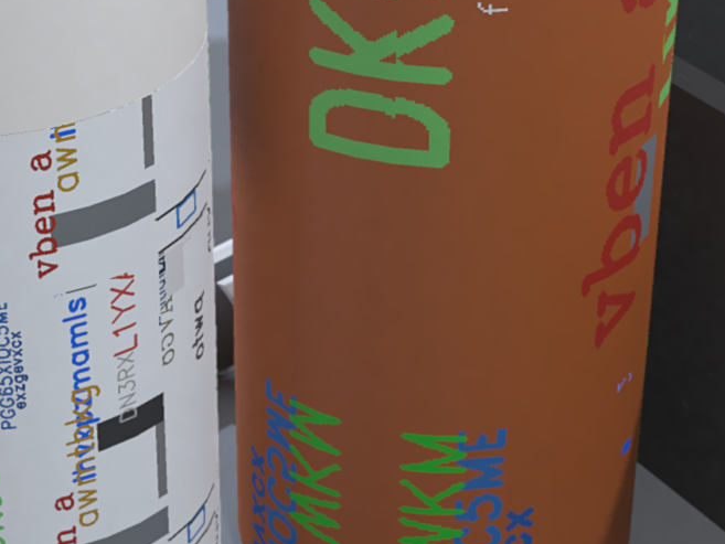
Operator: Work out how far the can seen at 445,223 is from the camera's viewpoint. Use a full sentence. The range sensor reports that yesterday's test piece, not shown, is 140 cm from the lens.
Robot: The z-distance from the camera to the can seen at 445,223 is 33 cm.
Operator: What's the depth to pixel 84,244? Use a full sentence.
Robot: Measured from the camera, pixel 84,244 is 30 cm away.
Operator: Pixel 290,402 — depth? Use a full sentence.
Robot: The depth of pixel 290,402 is 36 cm.
